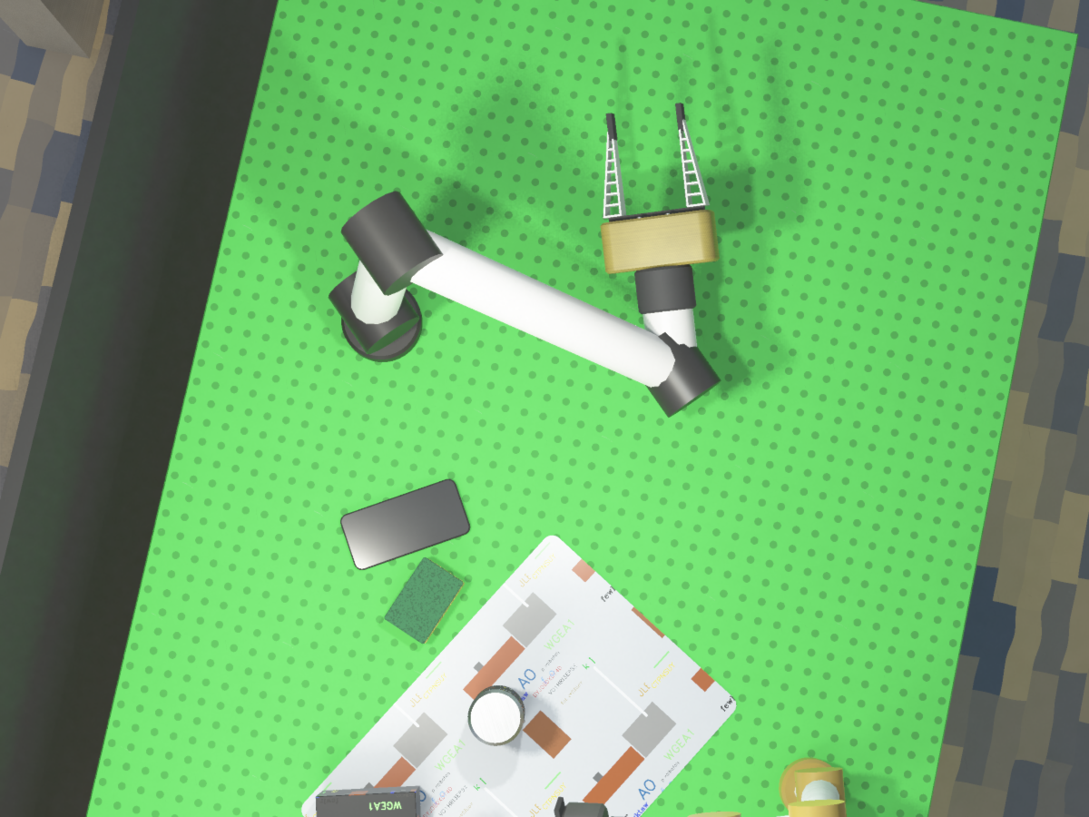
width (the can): 0.06 metres
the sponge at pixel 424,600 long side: 0.09 metres
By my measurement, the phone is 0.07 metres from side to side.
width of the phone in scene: 0.07 metres
